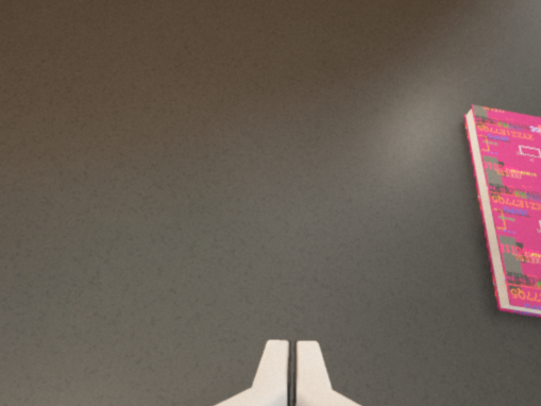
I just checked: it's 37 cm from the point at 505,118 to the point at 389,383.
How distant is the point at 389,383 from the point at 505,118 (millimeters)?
370 mm.
